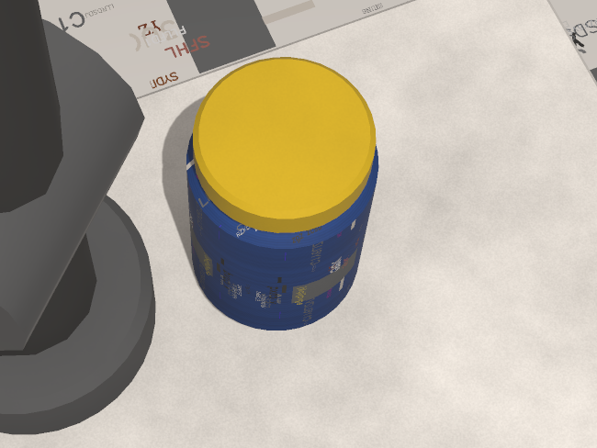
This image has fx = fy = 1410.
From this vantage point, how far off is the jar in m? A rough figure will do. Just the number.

0.45

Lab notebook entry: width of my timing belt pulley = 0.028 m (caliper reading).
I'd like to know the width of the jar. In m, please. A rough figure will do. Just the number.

0.06

